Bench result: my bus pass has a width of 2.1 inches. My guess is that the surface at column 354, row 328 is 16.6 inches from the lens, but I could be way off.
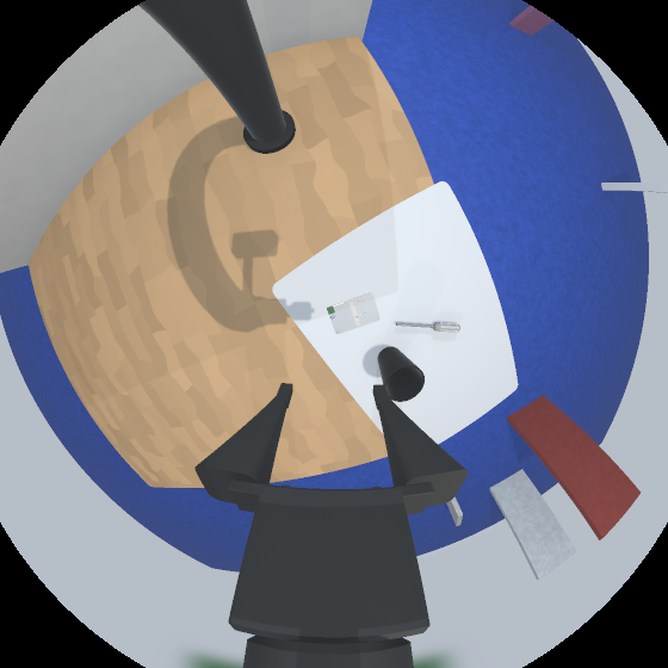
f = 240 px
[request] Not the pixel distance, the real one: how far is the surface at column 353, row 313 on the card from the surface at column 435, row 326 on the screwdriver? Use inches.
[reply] 6.3
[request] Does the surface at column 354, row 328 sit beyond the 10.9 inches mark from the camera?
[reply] yes
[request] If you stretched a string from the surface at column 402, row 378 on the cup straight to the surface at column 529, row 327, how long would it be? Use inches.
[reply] 55.9
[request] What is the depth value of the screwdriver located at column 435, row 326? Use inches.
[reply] 16.8
